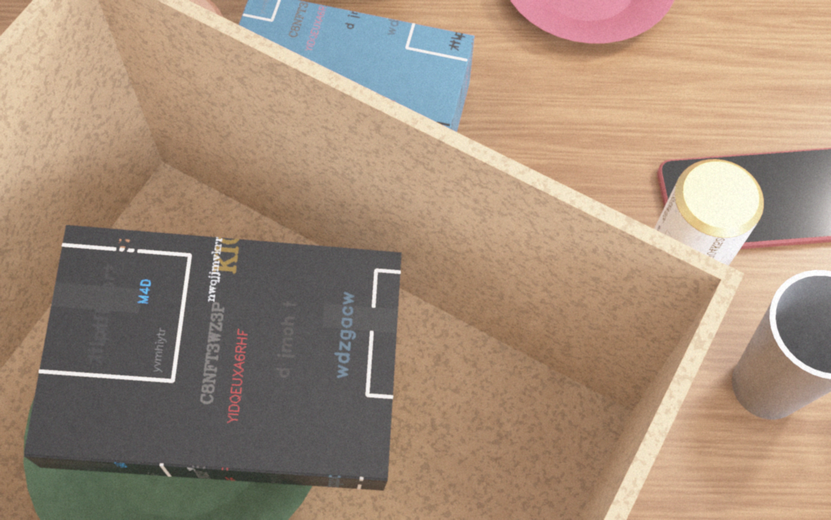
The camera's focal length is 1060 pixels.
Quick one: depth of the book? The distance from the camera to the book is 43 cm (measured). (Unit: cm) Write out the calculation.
Depth = 43.0 cm, as given
So the depth is 43.0 cm.
